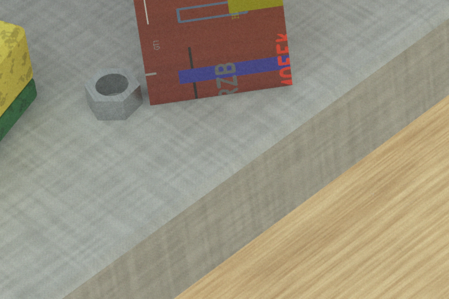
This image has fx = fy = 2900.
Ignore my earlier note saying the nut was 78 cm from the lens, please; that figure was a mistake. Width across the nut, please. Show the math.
Depth ~ 74.7 cm
Edges: (85, 94), (141, 94)
Apparent span = 141 - 85 = 56 px
Physical span = depth * apparent span / focal length = 74.7 * 56 / 2900 = 1.4 cm
